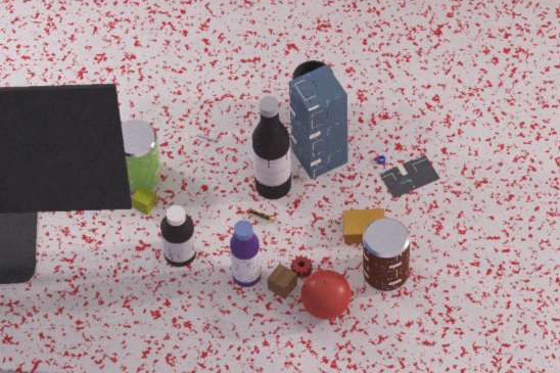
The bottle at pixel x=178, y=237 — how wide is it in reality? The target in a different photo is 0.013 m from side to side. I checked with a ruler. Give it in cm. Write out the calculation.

Distance from the camera ≈ 427.6 cm
Endpoints: (161, 237), (195, 234)
Span in pixels = √((195 - 161)² + (237 - 234)²) = 34 px
Focal length ≈ 2690 px
Real span = distance from the camera × span in pixels / focal length = 427.6 × 34 / 2690 = 5.4 cm
